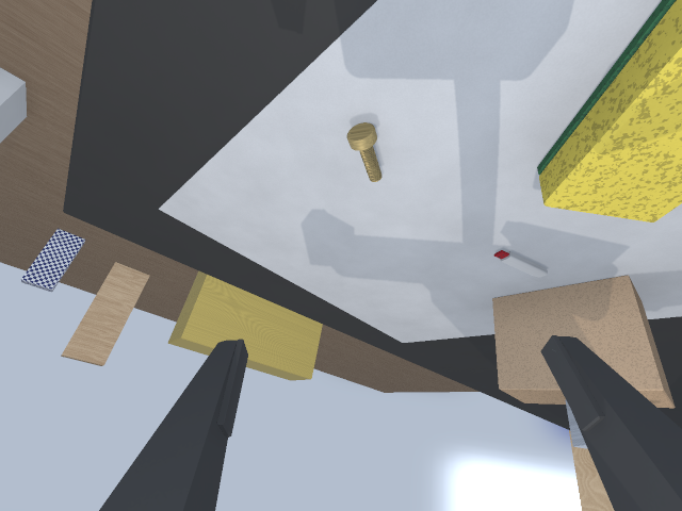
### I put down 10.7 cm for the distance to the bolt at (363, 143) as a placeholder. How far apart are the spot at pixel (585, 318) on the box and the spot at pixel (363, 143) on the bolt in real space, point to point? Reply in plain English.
Roughly 22.6 cm in a straight line.

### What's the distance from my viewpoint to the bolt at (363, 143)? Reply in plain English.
It's roughly 17.1 cm from the lens.

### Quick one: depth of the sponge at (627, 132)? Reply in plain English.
12.9 cm.

